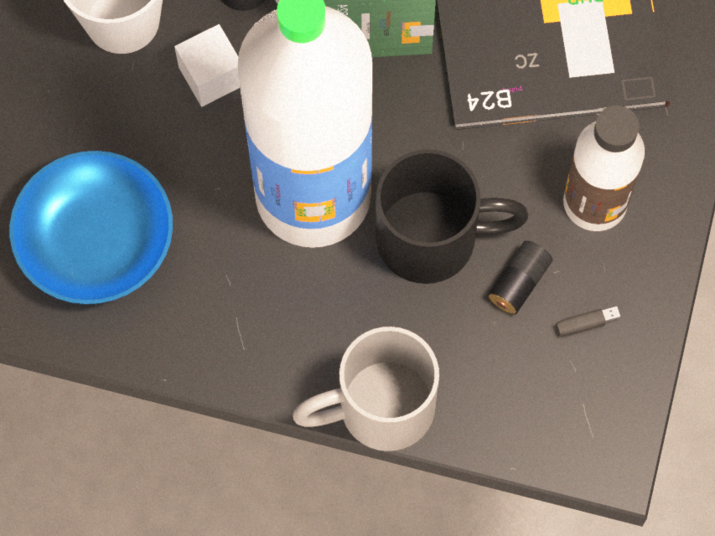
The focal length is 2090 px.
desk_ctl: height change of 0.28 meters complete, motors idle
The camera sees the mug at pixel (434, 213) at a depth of 1.58 meters.
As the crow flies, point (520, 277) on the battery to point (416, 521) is 0.75 meters.
